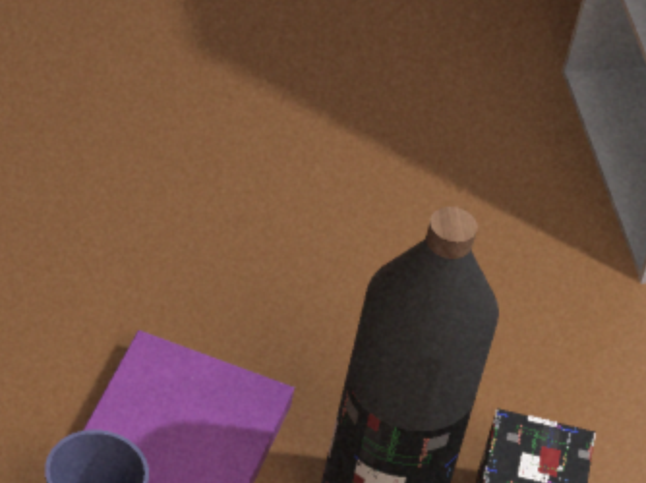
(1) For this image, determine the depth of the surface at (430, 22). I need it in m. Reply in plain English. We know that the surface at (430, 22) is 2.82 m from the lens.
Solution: The surface at (430, 22) has a depth from the camera of 2.82 m.
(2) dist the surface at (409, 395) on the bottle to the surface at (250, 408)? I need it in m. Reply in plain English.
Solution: From the surface at (409, 395) on the bottle to the surface at (250, 408) it is 0.28 m.
